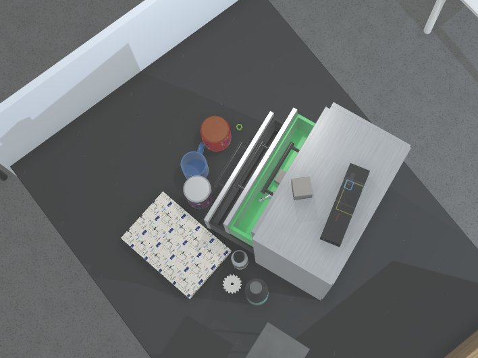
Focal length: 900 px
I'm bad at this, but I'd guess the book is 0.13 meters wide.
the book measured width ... 0.17 meters.
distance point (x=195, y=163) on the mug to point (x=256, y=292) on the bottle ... 0.47 meters.
